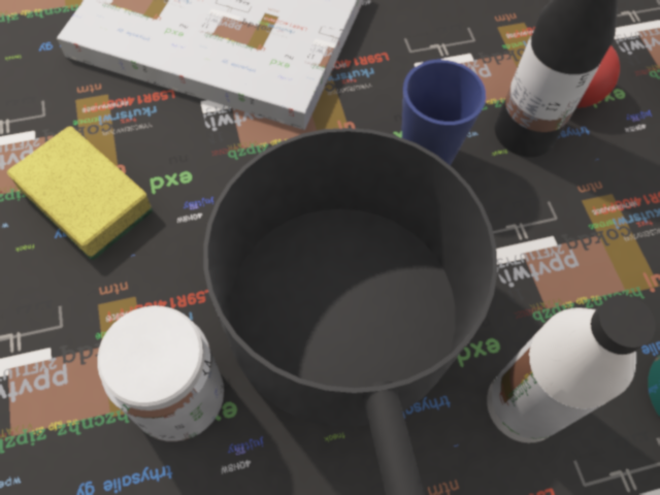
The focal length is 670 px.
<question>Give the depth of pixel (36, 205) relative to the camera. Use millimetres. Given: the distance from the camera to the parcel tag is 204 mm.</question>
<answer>586 mm</answer>
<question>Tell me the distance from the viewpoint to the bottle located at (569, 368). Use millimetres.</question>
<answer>390 mm</answer>
